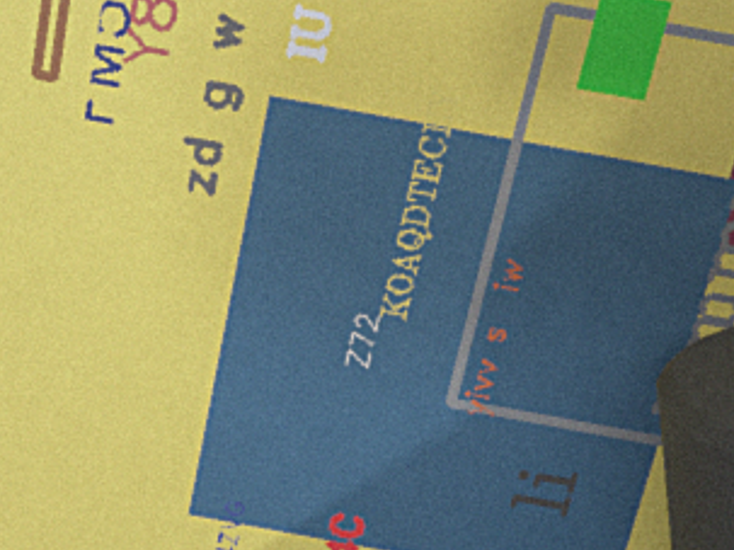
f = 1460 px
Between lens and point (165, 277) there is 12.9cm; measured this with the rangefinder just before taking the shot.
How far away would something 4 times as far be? 51.6cm
